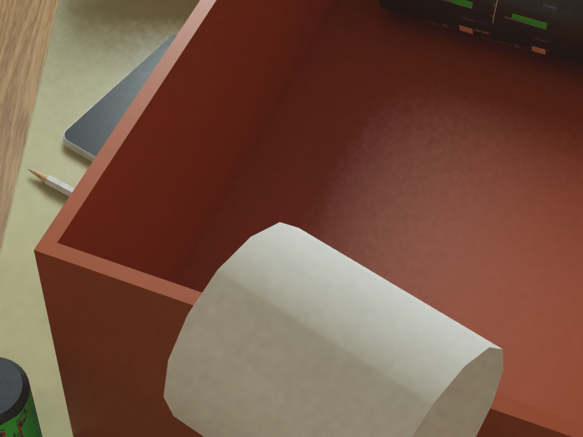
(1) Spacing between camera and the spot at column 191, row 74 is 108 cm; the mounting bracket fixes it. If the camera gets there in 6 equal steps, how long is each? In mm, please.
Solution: That comes to 180 mm.
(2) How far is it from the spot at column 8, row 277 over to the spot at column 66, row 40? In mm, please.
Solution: 265 mm
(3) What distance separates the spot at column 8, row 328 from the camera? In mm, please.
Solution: That's 1172 mm.
